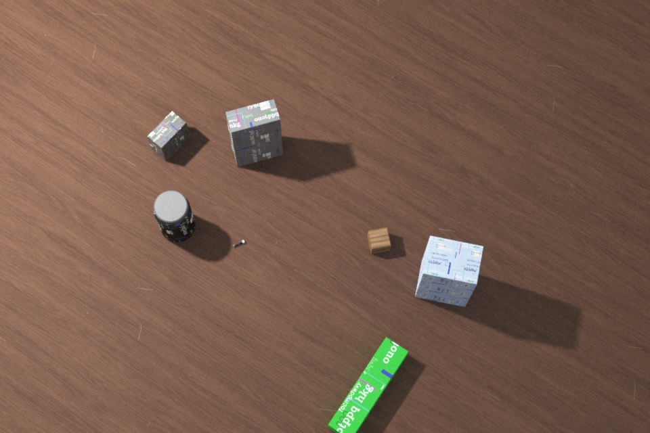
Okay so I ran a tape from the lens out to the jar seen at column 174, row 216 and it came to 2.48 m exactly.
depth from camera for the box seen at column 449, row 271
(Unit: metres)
2.39
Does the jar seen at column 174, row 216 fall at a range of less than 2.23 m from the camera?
No.
